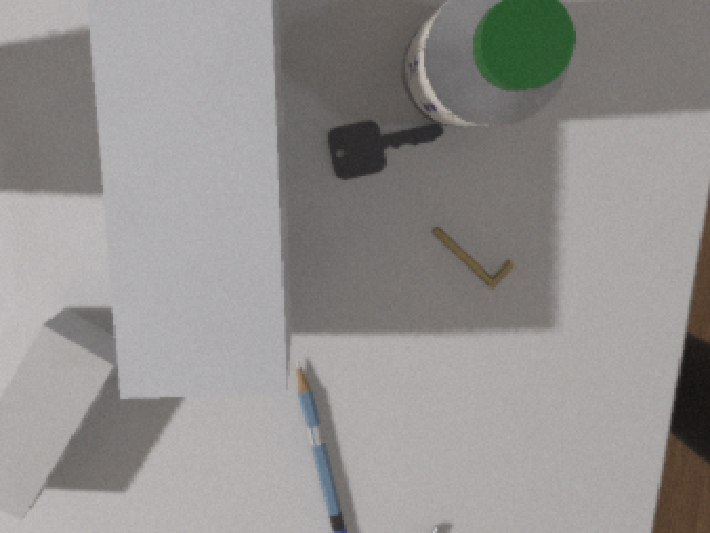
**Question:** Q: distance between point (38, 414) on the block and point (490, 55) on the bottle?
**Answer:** Approximately 248 millimetres.

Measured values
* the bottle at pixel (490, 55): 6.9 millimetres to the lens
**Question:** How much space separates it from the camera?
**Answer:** 6.9 millimetres can't be right. It looks like about 255 millimetres.

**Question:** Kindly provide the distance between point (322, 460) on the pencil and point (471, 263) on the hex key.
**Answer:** Approximately 122 millimetres.

